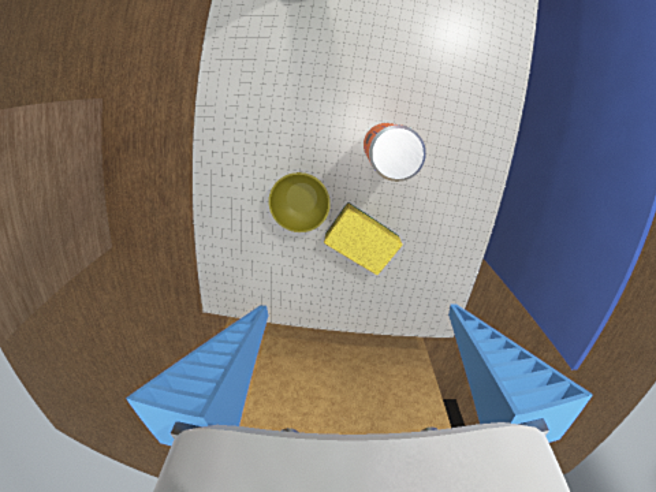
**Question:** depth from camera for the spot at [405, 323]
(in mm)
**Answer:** 568 millimeters.

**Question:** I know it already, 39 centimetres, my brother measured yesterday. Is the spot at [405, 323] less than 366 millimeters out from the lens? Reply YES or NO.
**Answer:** NO.

